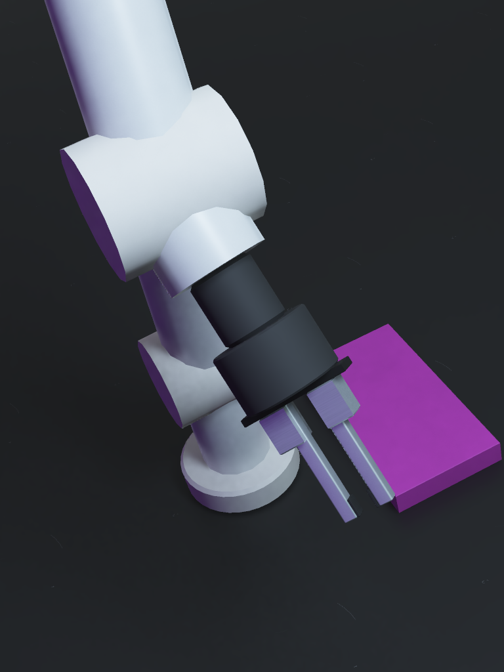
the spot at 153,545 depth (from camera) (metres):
1.143
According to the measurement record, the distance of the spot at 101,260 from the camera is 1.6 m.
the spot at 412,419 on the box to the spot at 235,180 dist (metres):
0.544
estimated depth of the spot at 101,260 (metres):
1.6
